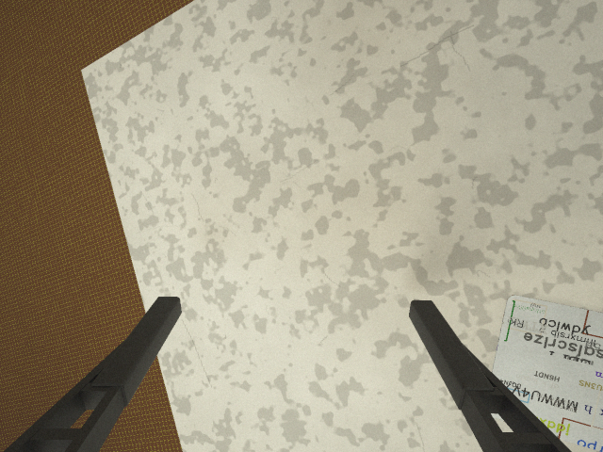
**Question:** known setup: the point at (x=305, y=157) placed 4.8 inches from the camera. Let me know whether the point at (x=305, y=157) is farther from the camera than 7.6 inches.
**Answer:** no

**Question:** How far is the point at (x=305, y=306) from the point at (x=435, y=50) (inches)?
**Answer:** 4.1 inches

